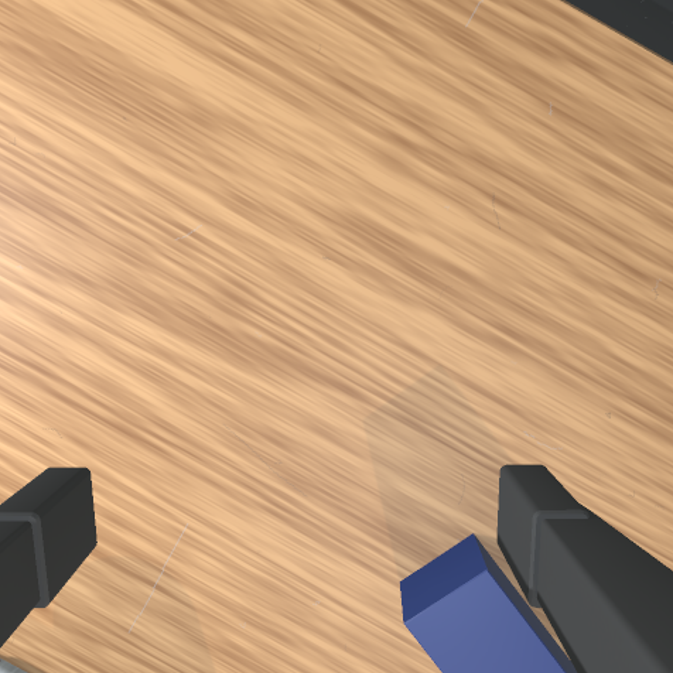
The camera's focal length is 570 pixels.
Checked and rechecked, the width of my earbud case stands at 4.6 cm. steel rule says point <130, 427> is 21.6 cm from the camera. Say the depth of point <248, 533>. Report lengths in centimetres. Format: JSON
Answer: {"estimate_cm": 21.8}
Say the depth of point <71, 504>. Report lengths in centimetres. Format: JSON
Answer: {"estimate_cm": 8.7}
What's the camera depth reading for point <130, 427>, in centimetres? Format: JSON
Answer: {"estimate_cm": 21.6}
